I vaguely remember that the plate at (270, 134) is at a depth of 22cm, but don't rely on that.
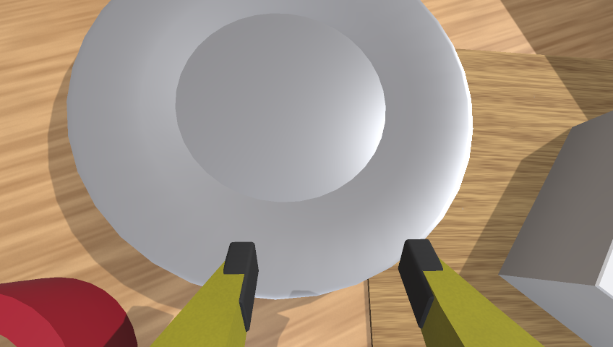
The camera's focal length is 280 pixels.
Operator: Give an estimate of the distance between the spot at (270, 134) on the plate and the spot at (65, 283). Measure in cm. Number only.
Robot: 13.6
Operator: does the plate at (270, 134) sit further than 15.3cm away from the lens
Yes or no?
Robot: yes
